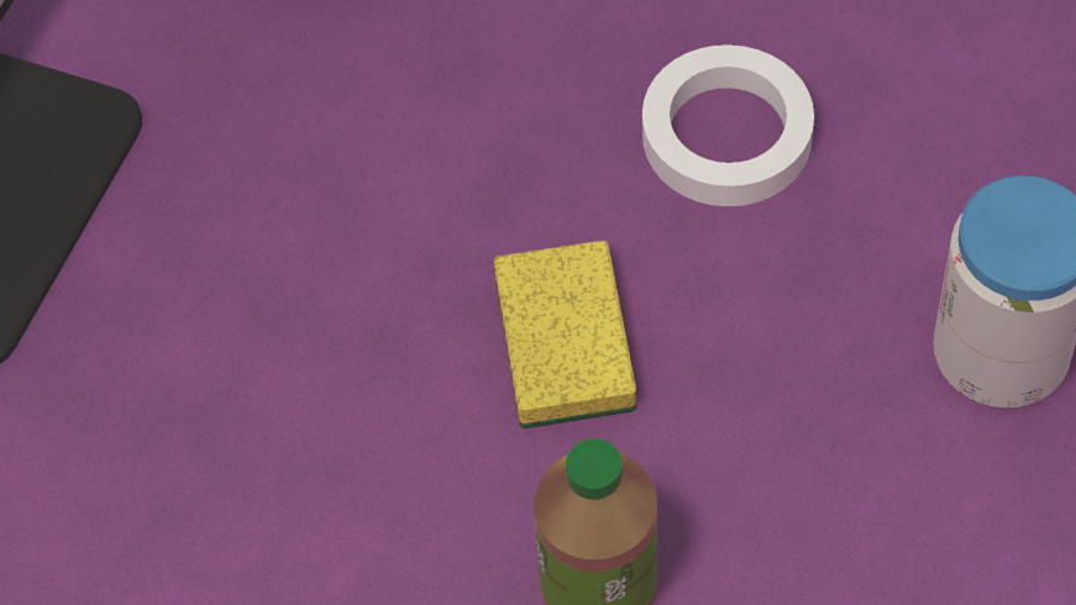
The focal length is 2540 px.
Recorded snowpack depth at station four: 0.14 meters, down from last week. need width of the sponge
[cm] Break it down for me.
Depth ≈ 154.8 cm
Edges: (507, 343), (623, 324)
Span in the image = √((623 - 507)² + (343 - 324)²) = 118 px
True span = depth · span in the image / focal length = 154.8 · 118 / 2540 = 7.2 cm
